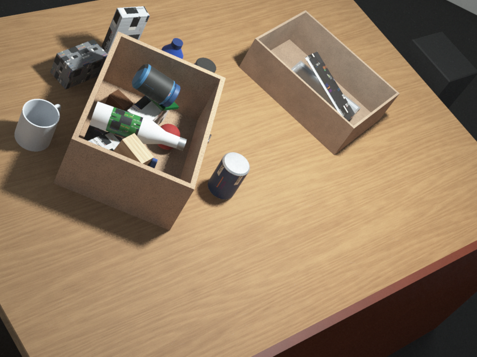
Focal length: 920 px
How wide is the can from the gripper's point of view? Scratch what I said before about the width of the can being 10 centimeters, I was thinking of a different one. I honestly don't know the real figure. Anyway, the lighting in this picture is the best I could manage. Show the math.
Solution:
Distance ≈ 228.7 cm
Edges: (216, 168), (240, 183)
Apparent size = √((240 − 216)² + (183 − 168)²) = 28 px
Actual size = distance × apparent size ÷ focal length = 228.7 × 28 ÷ 920 = 7.0 cm
